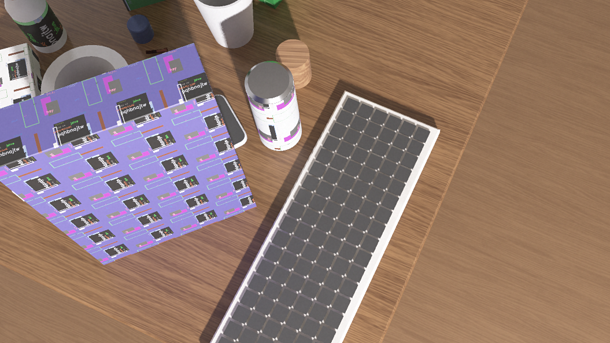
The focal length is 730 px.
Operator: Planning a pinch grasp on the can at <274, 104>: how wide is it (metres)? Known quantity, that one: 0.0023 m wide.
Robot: That 0.0023 m doesn't fit this picture. I'd estimate 0.05 m.
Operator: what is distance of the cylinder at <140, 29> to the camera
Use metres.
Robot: Approximately 0.941 m
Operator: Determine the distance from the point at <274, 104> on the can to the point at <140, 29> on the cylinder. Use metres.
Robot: Approximately 0.266 m
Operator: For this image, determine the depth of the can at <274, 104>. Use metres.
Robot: Approximately 0.789 m
